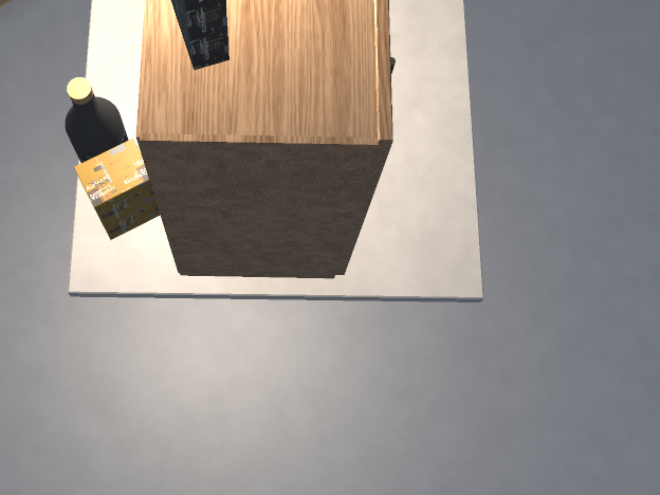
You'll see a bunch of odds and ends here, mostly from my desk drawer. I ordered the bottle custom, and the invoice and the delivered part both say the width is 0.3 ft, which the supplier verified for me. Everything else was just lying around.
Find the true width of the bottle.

0.3 ft

